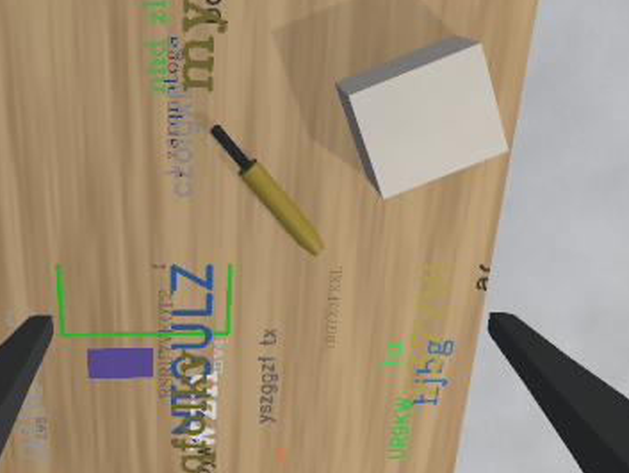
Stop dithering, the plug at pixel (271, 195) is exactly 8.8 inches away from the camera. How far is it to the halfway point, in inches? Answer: 4.4
